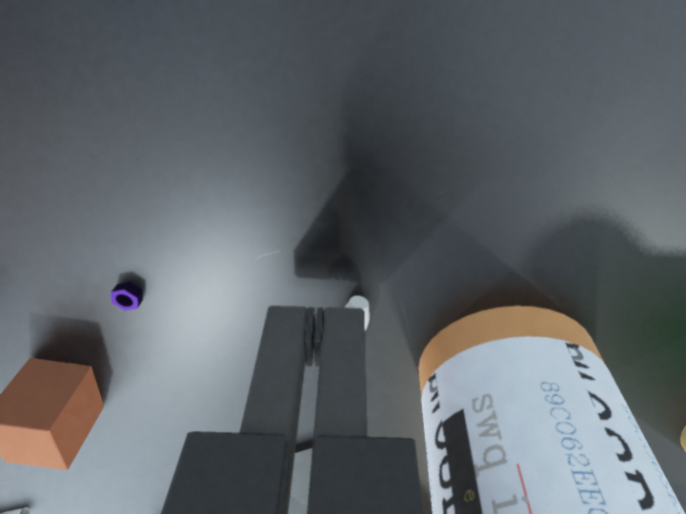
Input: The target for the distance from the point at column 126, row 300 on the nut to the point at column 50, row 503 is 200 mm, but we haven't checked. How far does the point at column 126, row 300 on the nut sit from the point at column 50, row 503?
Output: Straight line: 216 mm.
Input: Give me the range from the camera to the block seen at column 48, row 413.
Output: Somewhere near 174 mm.
